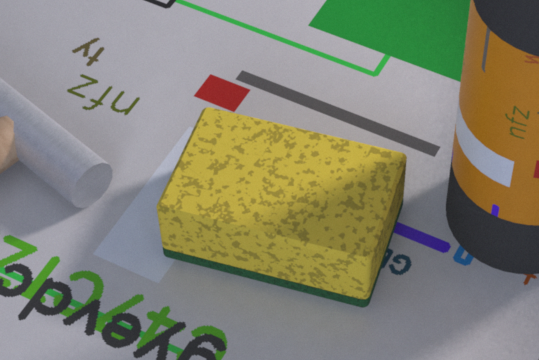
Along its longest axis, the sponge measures 4.3 inches.
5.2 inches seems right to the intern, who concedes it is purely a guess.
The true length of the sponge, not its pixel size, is 4.3 inches.
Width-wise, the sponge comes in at 3 inches.
